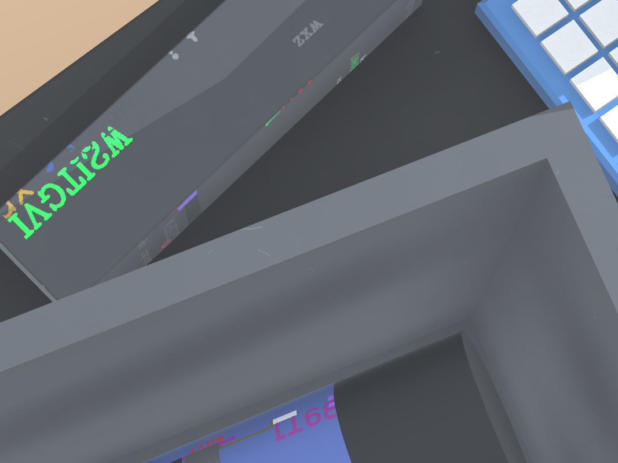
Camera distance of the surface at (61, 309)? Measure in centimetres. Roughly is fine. 45 cm
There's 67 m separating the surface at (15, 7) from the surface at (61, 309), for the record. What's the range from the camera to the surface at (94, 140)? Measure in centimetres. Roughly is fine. 65 cm
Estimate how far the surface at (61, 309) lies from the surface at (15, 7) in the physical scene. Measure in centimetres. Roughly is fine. I think there's been a mix-up: it looks like 67 cm, not 67 m.
